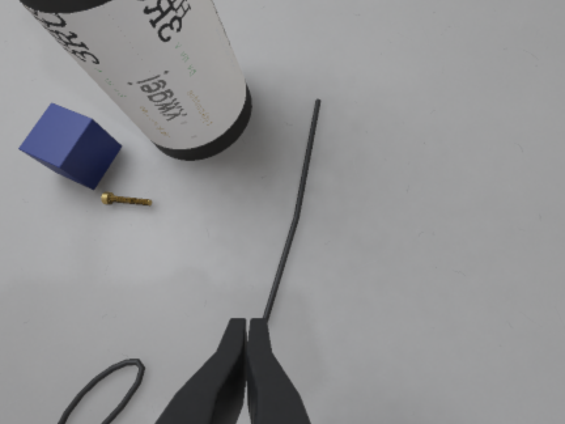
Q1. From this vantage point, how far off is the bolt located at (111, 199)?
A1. 0.247 m

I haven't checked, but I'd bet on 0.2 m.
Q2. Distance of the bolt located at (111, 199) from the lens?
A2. 0.247 m

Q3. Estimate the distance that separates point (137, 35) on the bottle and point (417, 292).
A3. 0.168 m

